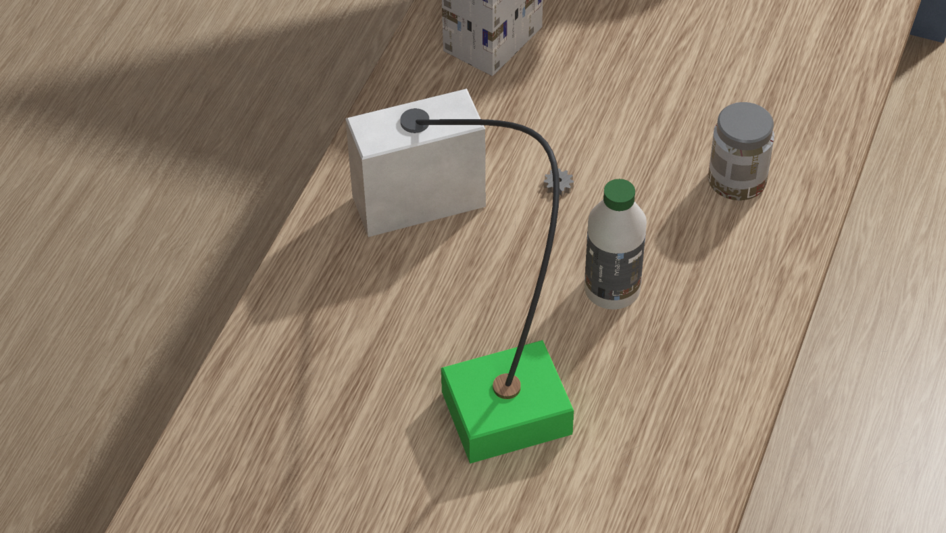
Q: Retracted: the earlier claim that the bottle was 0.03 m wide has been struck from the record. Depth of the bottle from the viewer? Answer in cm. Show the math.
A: Real span ≈ 5.6 cm
Edges: (586, 242), (644, 245)
Span in pixels = √((644 − 586)² + (245 − 242)²) = 58 px
Focal length ≈ 1930 px
Depth = focal length × real span / span in pixels = 1930 × 5.6 / 58 = 186.3 cm
